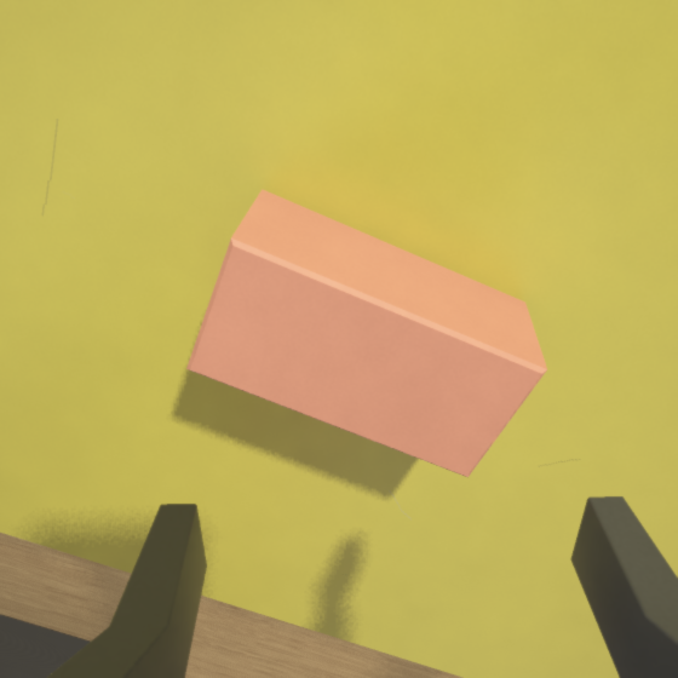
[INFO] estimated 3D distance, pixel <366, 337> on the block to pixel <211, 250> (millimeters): 59
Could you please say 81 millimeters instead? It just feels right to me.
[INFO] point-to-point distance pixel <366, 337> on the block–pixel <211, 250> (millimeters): 59
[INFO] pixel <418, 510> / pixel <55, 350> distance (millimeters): 135
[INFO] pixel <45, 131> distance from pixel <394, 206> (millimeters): 94
